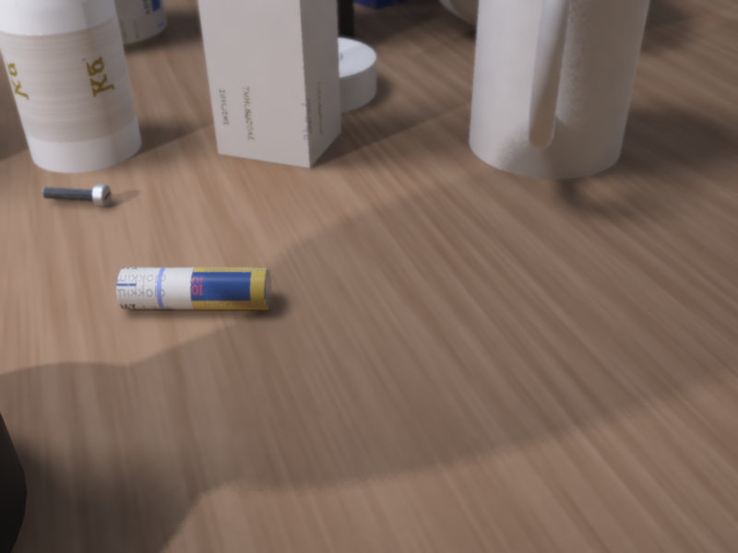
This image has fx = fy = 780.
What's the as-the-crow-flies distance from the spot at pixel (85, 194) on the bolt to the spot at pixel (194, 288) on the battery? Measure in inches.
3.7 in
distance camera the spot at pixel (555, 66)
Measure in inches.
11 in
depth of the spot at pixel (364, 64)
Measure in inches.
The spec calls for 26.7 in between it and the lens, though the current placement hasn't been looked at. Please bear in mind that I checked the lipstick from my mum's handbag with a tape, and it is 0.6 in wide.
16 in
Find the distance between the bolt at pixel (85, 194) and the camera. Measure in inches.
12.8 in
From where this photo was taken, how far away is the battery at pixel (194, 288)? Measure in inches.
10.2 in
